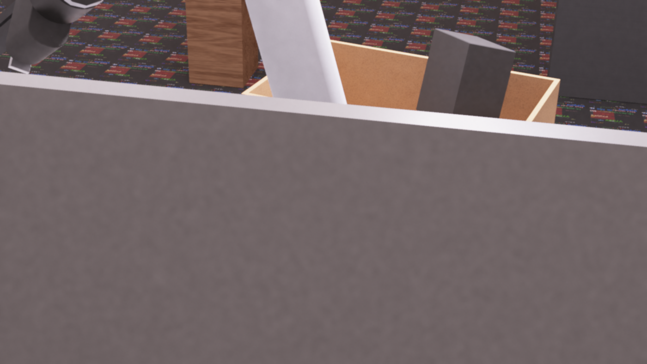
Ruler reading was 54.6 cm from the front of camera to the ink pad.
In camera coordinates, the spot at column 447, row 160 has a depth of 59.2 cm.
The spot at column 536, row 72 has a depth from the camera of 350.7 cm.
